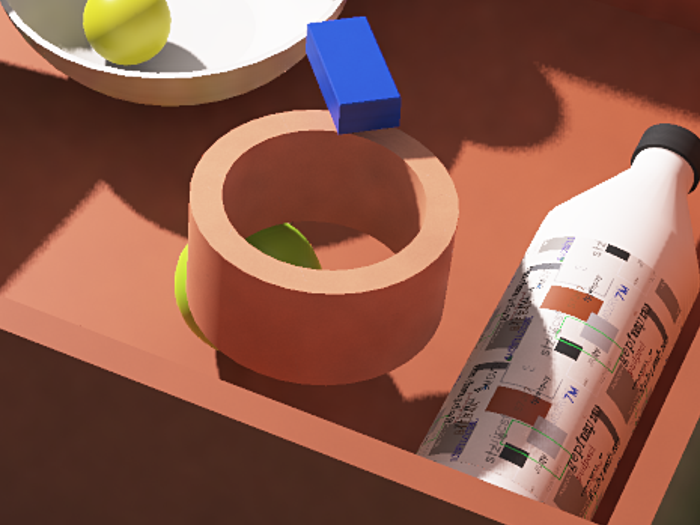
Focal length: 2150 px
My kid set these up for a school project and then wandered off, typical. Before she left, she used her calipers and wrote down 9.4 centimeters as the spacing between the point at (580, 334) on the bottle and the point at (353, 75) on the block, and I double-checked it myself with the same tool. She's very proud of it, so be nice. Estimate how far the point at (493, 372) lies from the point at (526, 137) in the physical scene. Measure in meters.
I get 0.137 m.

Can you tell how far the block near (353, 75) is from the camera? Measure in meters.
0.59 m.

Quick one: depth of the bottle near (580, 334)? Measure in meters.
0.576 m.

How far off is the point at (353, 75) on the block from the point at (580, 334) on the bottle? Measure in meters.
No need to estimate: it's 0.094 m.

